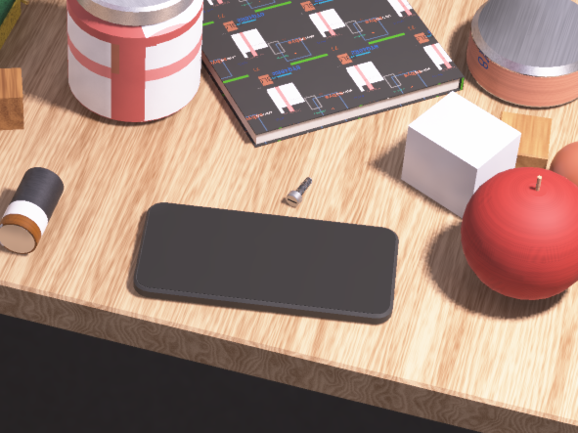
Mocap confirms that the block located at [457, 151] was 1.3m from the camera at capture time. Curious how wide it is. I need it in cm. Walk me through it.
Depth ≈ 130.0 cm (as stated)
Opposite edges: (411, 124), (492, 176)
Span in the image = √((492 − 411)² + (176 − 124)²) = 96 px
Focal length ≈ 2140 px
Real span = depth × span in the image ÷ focal length = 130.0 × 96 ÷ 2140 = 5.8 cm
